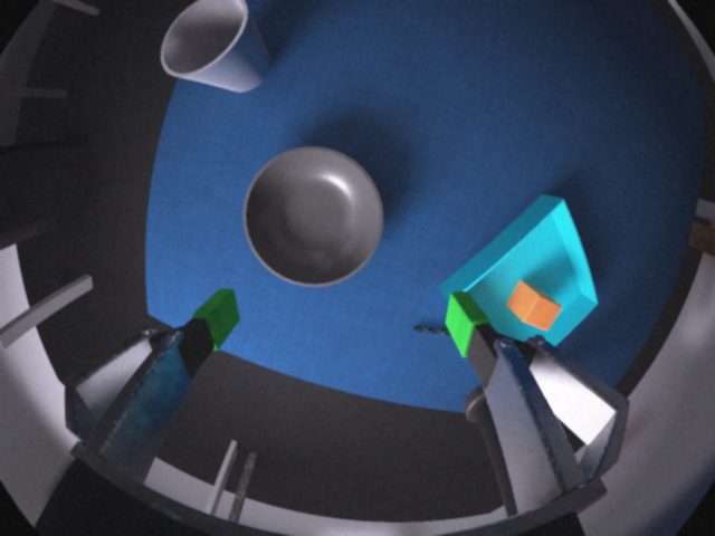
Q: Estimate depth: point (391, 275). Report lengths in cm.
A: 26.9 cm
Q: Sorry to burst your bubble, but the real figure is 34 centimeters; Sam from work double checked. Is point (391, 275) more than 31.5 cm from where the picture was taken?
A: yes
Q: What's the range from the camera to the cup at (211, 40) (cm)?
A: 18.4 cm
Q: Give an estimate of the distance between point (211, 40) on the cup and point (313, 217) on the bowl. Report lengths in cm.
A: 26.7 cm
